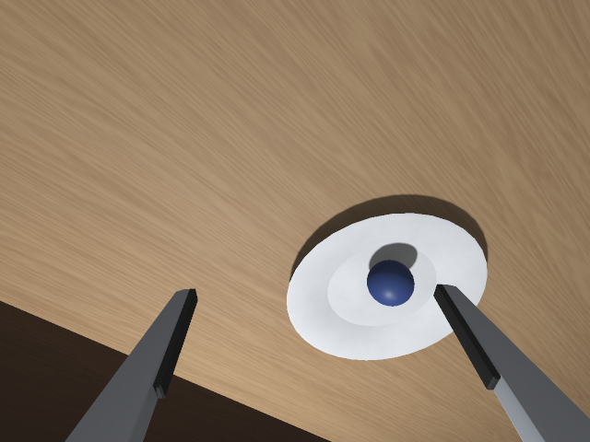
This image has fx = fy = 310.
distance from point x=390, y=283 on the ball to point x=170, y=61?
about 242 millimeters
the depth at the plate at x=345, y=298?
about 326 millimeters
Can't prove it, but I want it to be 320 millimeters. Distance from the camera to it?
about 326 millimeters
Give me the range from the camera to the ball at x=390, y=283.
about 268 millimeters
